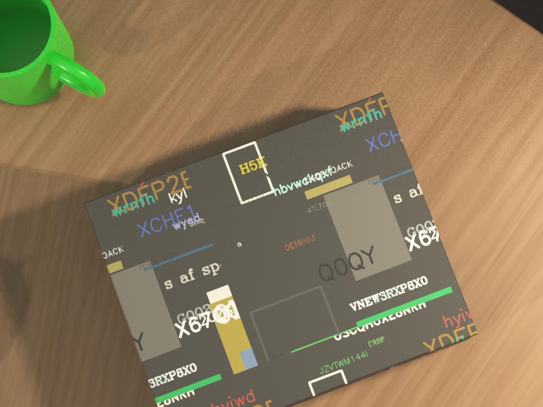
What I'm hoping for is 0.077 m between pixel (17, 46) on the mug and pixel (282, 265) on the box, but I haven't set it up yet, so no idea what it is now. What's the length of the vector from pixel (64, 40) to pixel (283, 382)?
0.273 m
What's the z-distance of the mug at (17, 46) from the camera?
1.112 m
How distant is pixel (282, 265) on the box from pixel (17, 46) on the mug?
0.253 m
